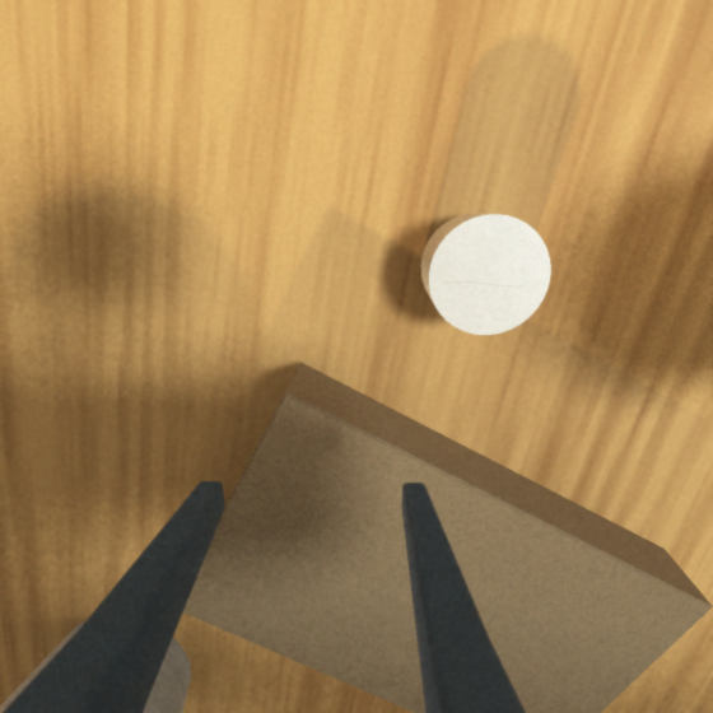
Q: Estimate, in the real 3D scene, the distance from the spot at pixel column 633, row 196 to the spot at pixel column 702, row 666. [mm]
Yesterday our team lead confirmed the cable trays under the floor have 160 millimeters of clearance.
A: 188
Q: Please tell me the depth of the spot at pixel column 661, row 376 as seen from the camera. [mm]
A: 144
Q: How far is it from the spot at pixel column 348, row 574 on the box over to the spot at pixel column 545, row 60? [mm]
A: 157
